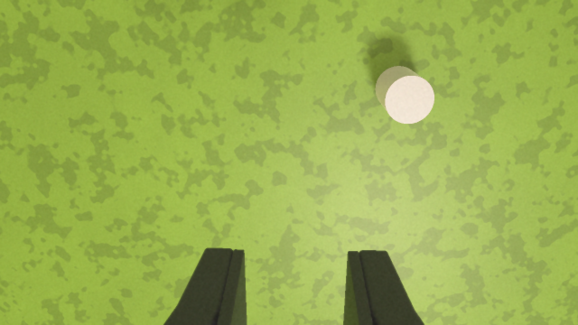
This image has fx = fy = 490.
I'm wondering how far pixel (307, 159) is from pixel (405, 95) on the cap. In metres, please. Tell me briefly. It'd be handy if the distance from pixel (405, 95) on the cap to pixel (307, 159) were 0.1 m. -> Around 0.057 m.
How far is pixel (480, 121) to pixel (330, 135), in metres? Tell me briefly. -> Estimated: 0.067 m.
